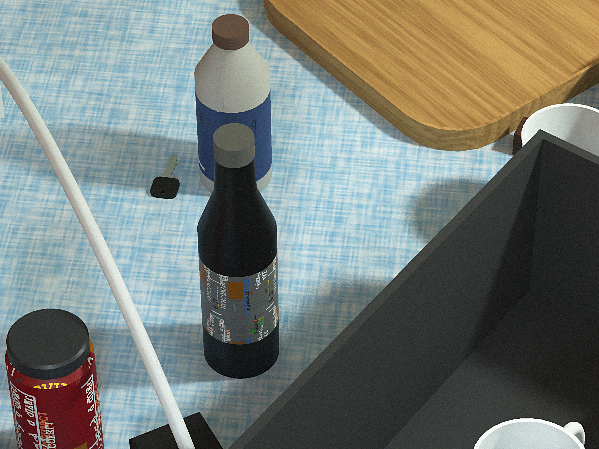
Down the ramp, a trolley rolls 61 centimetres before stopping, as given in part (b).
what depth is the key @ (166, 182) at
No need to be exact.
200 centimetres.
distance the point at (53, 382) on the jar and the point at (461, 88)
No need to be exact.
56 centimetres.
